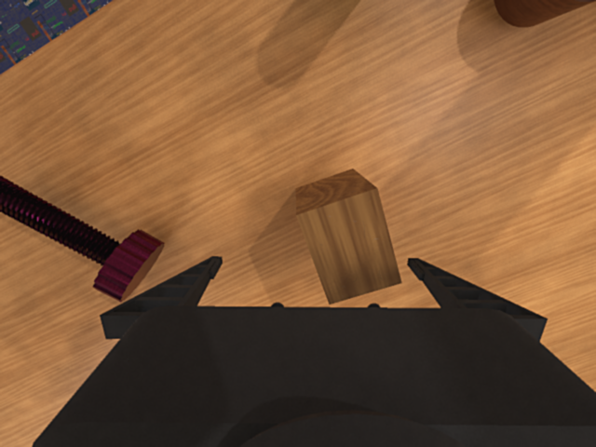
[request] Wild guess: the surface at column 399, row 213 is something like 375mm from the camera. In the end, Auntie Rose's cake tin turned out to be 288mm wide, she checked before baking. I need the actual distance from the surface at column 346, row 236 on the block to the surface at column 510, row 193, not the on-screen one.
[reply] 148mm.
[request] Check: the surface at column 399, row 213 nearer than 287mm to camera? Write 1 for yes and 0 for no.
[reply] 1
